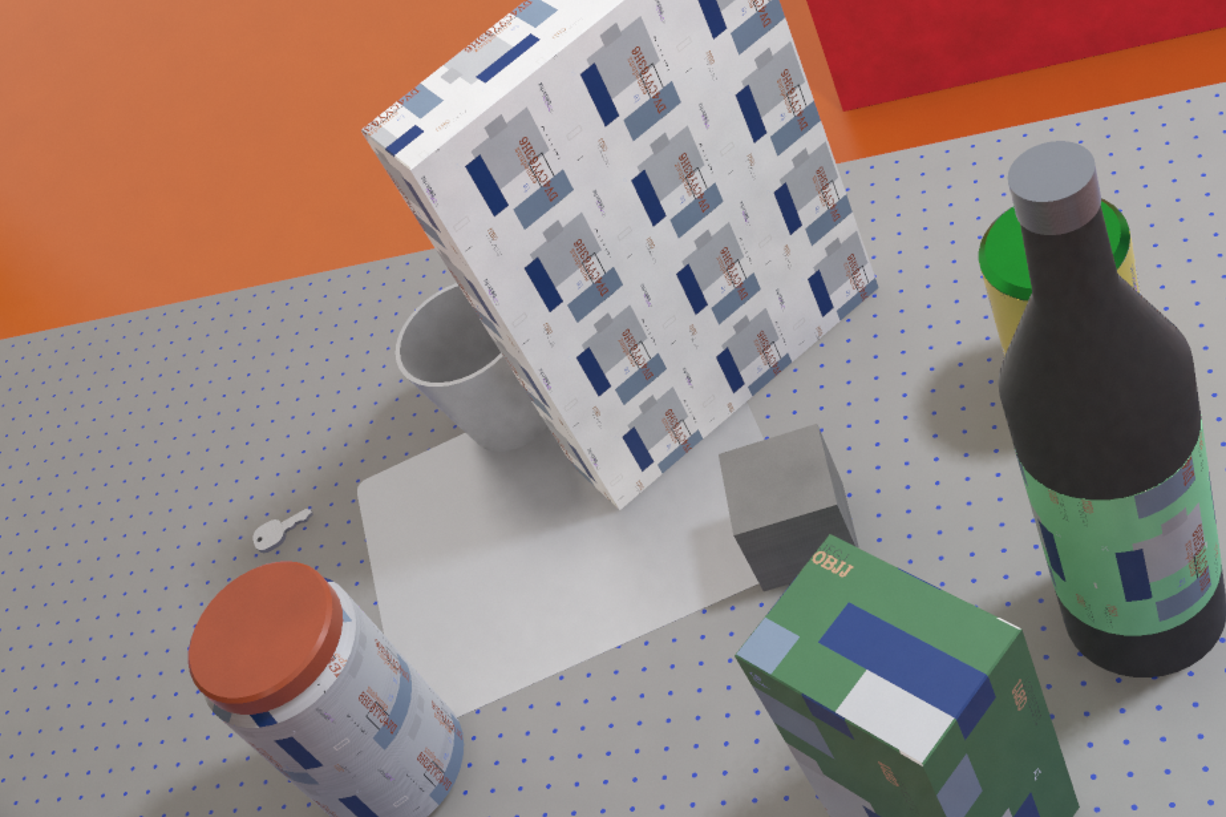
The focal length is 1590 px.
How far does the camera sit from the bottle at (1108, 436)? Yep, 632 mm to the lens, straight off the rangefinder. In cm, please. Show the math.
Distance from the camera = 63.2 cm, as given
There's nothing to calculate: the depth is 63.2 cm.
